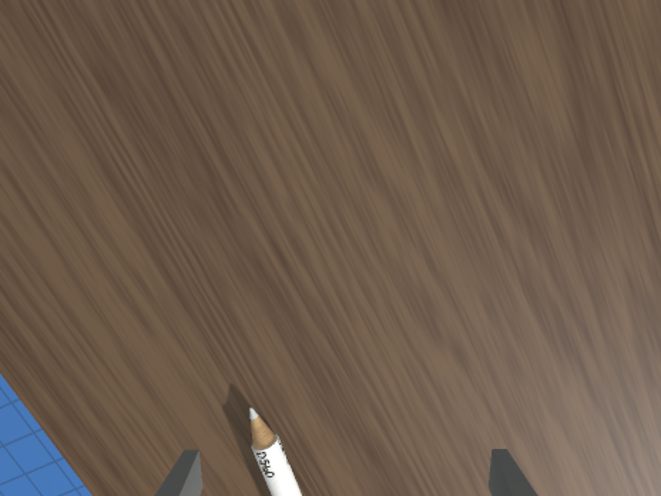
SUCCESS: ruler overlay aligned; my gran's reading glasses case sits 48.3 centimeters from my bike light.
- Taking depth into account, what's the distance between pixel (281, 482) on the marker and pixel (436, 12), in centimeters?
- 23.8 cm.
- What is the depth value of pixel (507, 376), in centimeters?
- 25.8 cm.
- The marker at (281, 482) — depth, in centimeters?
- 26.2 cm.
